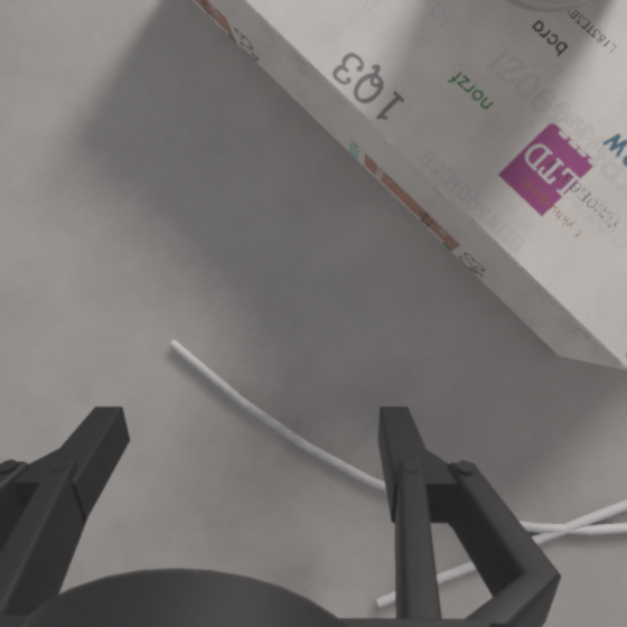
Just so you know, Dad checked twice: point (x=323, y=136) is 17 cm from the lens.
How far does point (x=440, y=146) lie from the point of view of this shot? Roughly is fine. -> 13 cm
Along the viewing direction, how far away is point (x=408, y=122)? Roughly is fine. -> 13 cm
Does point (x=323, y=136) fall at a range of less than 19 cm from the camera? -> yes
